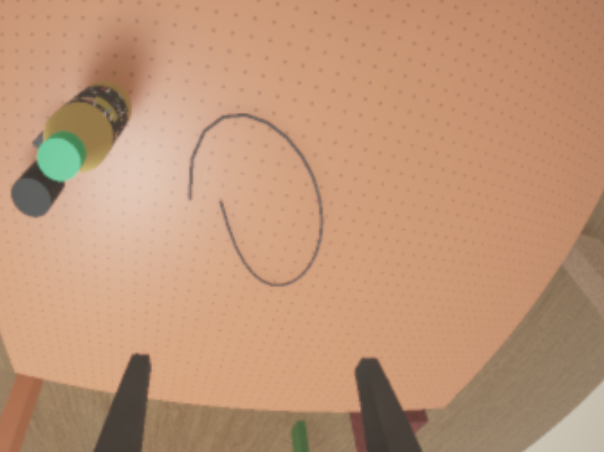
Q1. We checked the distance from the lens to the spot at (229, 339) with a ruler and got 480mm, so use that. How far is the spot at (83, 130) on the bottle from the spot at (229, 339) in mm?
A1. 342mm

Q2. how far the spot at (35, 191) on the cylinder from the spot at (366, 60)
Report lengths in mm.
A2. 314mm

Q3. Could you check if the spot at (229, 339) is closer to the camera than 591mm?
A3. yes

